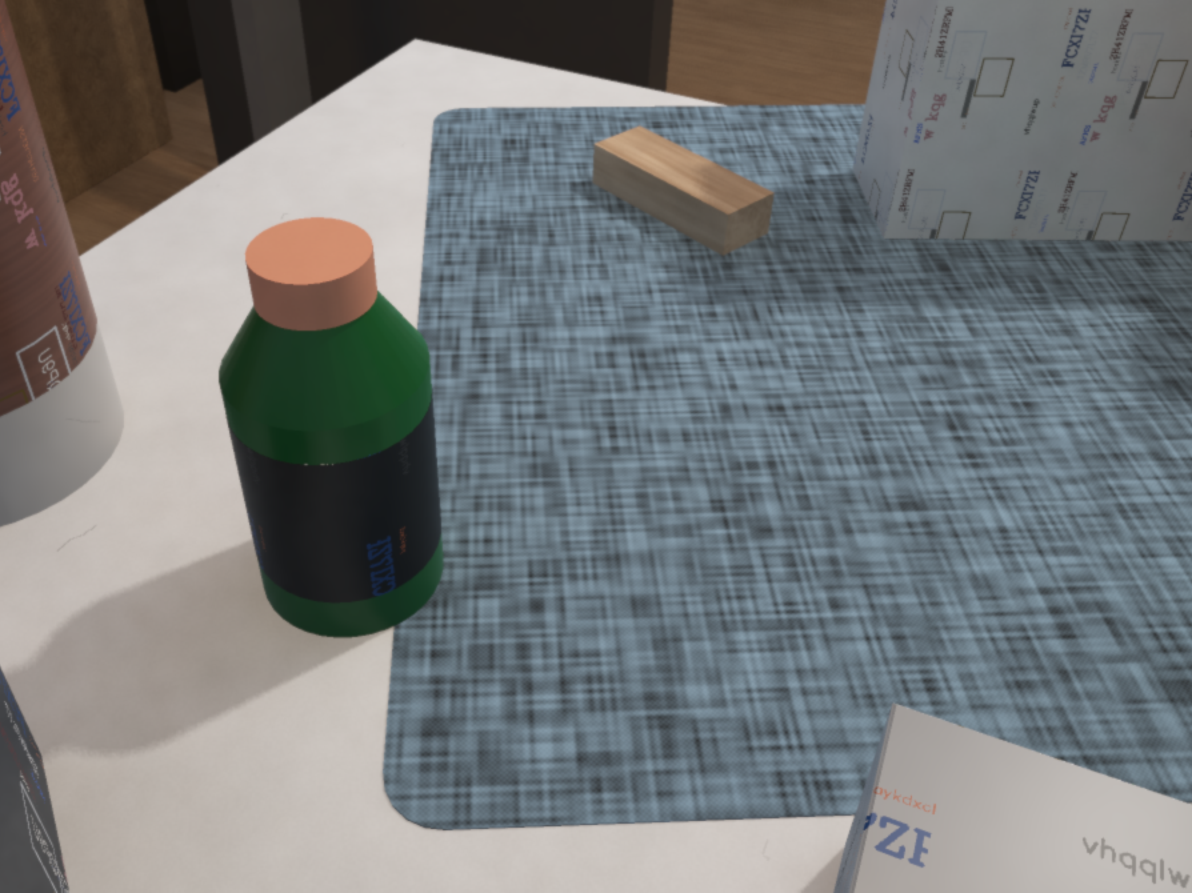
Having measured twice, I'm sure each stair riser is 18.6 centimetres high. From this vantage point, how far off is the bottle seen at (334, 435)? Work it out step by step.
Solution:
Actual size ≈ 5.1 cm
Opposite edges: (233, 447), (432, 406)
Size in pixels = √((432 - 233)² + (447 - 406)²) = 203 px
Focal length ≈ 1130 px
Depth = focal length · actual size / size in pixels = 1130 · 5.1 / 203 = 28.4 cm
